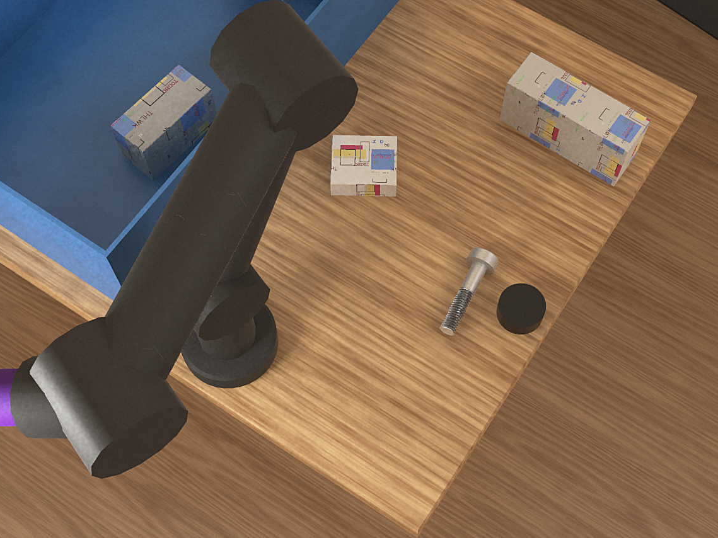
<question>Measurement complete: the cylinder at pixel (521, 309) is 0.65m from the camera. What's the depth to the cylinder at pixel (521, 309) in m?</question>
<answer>0.65m</answer>
